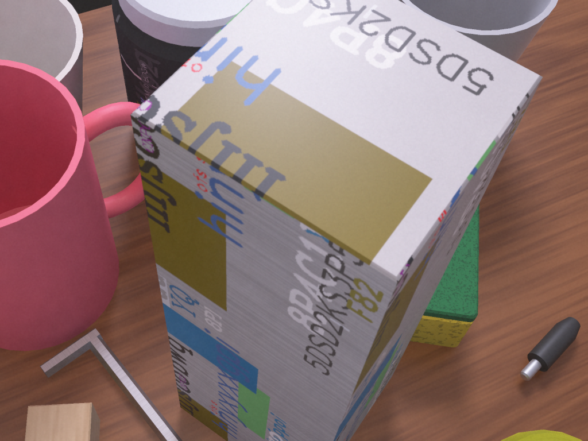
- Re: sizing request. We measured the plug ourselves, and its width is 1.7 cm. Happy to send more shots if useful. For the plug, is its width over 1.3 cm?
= Yes
